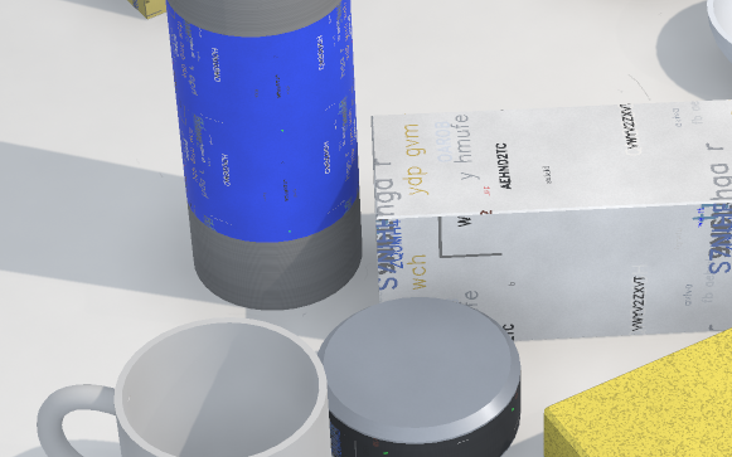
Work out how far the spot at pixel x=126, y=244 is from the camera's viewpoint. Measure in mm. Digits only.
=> 1159
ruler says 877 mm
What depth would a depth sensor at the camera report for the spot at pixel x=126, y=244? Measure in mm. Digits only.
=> 877
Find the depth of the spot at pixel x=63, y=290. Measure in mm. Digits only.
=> 861
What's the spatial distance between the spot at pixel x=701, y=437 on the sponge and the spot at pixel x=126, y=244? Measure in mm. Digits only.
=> 223
